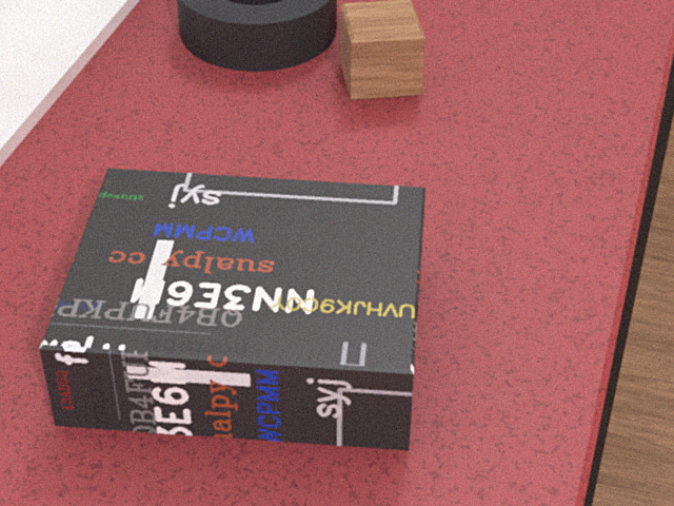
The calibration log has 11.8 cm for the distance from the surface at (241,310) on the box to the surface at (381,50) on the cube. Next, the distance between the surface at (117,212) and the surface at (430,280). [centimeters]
7.6 cm

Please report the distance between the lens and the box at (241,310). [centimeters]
26.8 cm

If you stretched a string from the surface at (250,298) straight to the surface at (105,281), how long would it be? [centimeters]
3.1 cm

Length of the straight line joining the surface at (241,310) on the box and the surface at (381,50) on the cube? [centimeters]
11.8 cm

